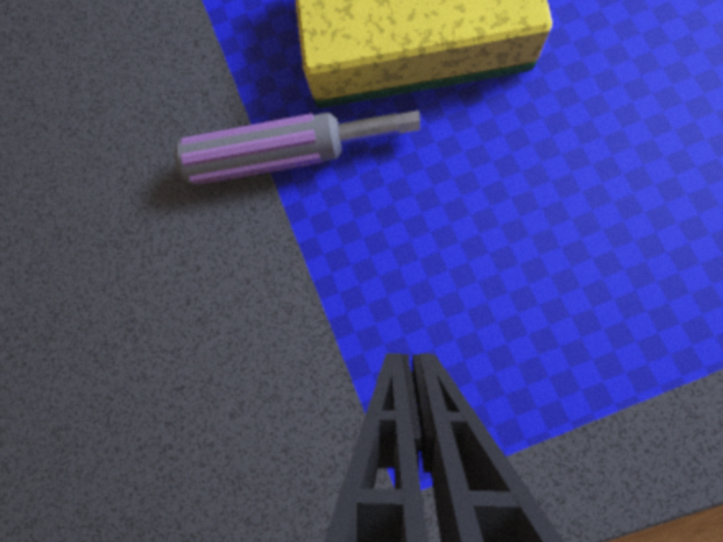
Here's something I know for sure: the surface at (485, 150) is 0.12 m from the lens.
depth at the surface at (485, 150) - 0.12 m
